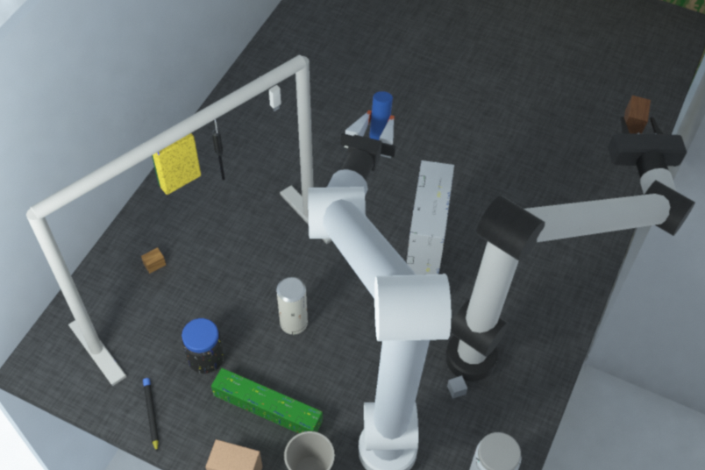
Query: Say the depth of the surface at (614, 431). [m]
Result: 2.54m.
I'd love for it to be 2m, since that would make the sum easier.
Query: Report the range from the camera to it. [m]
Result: 2.54m.
